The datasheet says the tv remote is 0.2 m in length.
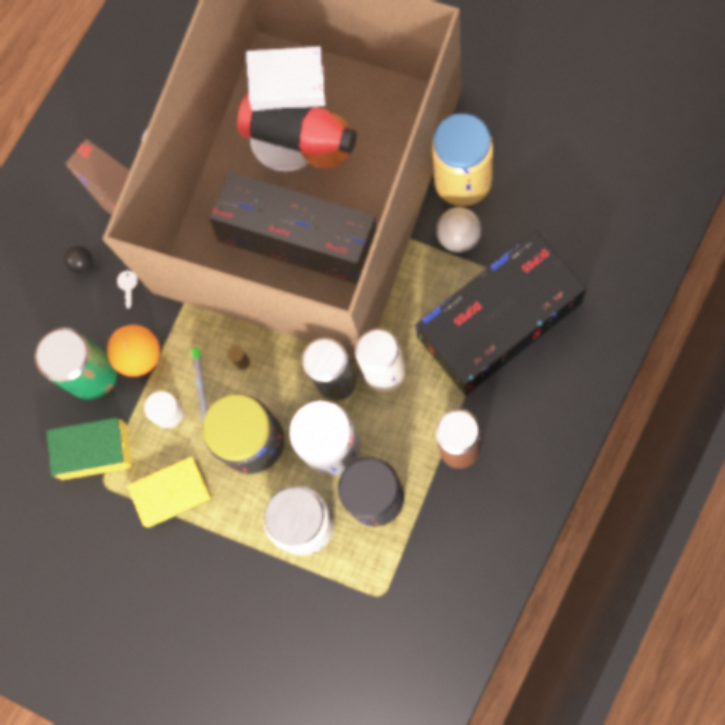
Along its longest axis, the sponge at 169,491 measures 0.1 m.
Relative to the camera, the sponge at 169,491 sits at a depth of 1.5 m.
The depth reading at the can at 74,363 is 1.5 m.
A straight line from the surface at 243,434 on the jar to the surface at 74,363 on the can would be 0.2 m long.
